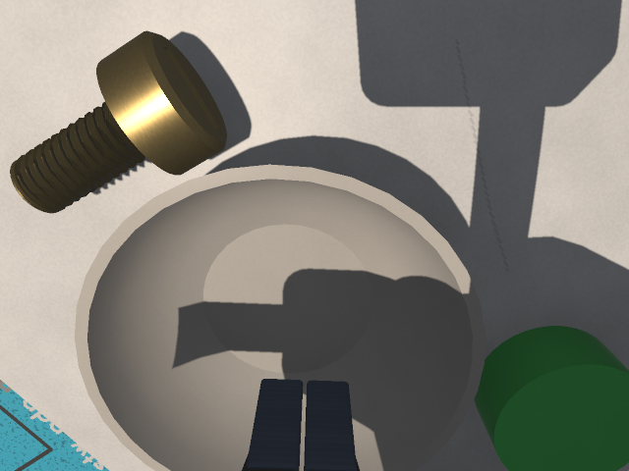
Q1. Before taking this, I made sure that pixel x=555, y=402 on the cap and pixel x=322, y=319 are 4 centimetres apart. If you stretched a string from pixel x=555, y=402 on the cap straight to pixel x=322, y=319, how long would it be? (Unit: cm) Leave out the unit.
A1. 4

